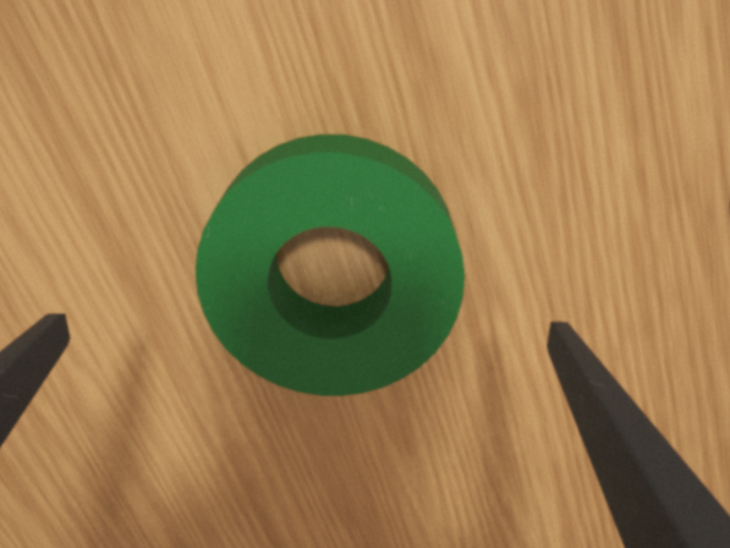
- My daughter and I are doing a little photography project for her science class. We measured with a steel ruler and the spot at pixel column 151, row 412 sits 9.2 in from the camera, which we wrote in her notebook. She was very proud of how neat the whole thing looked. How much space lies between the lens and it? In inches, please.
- 9.2 in.
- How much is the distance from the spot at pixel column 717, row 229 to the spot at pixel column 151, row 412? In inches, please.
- 7.7 in.
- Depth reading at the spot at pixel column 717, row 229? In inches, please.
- 8 in.
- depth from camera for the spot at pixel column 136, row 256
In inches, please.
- 8.2 in.
